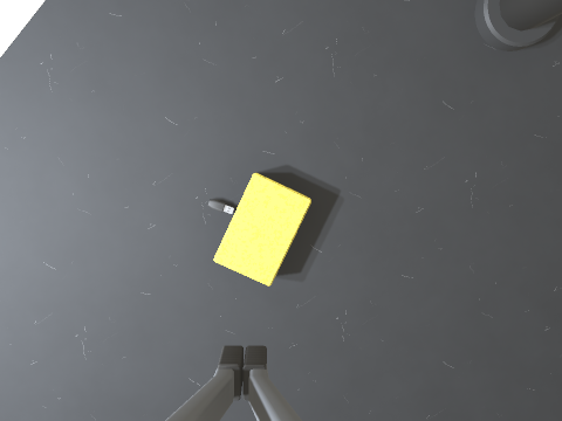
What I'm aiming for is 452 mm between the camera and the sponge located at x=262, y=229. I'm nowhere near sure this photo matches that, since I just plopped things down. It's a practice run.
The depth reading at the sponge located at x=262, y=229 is 415 mm.
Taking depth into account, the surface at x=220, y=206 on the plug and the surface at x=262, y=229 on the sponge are 62 mm apart.
